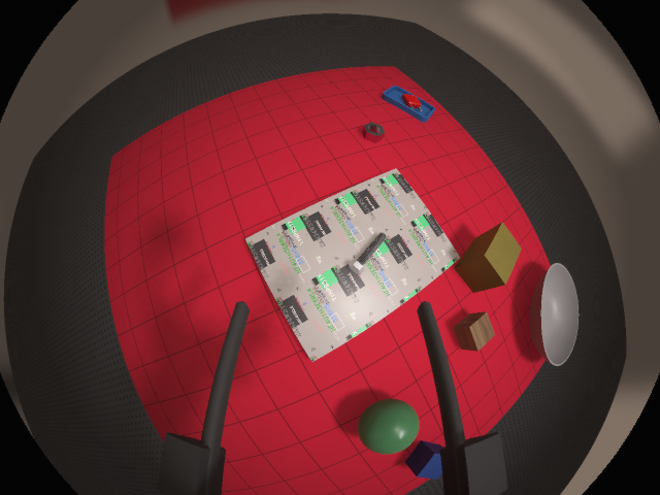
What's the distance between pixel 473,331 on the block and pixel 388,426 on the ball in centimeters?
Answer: roughly 14.8 cm
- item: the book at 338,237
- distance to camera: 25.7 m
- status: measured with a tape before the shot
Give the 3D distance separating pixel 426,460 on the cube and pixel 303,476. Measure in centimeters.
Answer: roughly 15.4 cm
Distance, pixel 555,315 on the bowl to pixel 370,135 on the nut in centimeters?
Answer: roughly 50.2 cm
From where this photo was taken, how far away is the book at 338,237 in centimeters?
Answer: That 25.7 m doesn't fit this picture. I'd estimate 25.7 cm.
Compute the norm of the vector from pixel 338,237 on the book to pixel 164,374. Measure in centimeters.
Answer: roughly 29.1 cm
